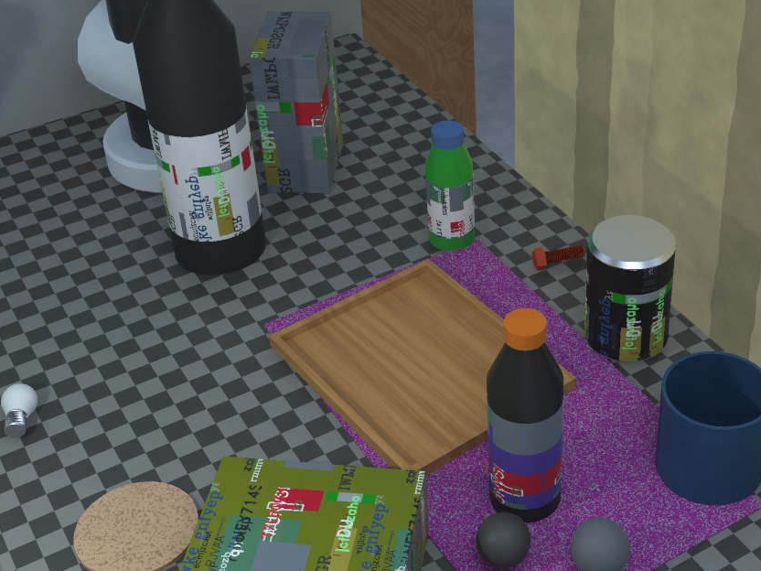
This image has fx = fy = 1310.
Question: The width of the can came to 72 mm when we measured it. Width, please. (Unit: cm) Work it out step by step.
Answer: Real span ~ 7.2 cm (your figure)
So the width is 7.2 cm.
